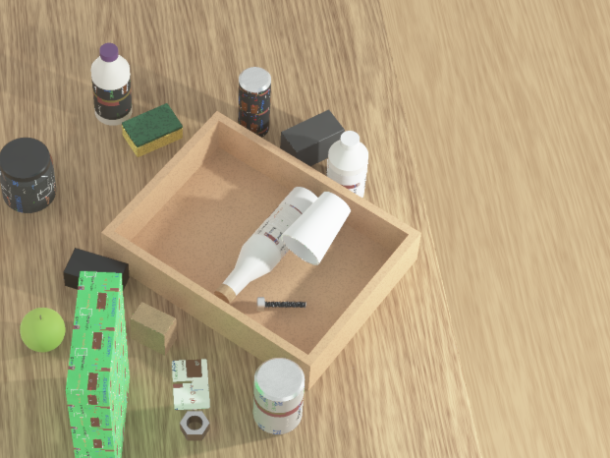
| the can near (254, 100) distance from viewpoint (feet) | 10 |
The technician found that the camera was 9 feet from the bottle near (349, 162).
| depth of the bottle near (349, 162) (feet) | 9 |
